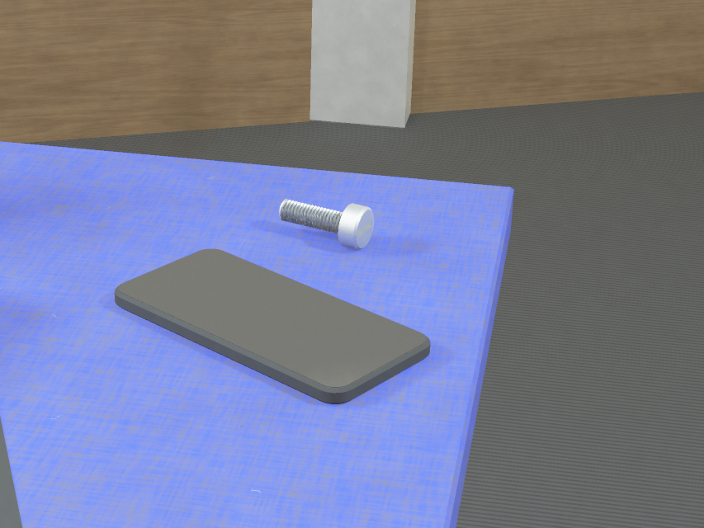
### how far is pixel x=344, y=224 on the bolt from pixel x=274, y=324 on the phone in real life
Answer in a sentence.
Pixel x=274, y=324 on the phone and pixel x=344, y=224 on the bolt are 4 in apart.

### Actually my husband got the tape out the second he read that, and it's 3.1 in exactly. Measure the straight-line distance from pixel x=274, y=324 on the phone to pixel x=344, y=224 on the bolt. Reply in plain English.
Straight-line distance, pixel x=274, y=324 on the phone to pixel x=344, y=224 on the bolt: 3.1 in.

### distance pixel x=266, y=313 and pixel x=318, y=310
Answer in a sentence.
Measured point to point, pixel x=266, y=313 and pixel x=318, y=310 are 0.8 in apart.

